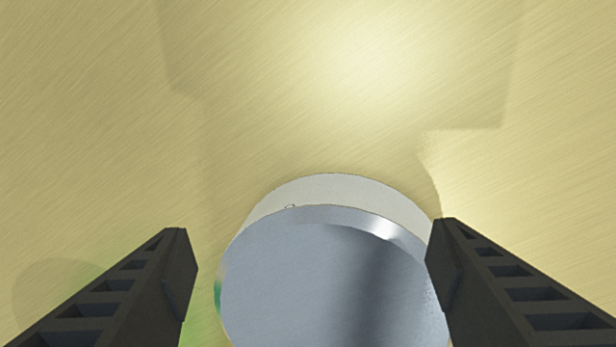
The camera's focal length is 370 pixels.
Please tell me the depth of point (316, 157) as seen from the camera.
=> Roughly 0.14 m from the viewpoint.
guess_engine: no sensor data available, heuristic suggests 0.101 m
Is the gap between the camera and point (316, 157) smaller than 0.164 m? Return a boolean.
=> True
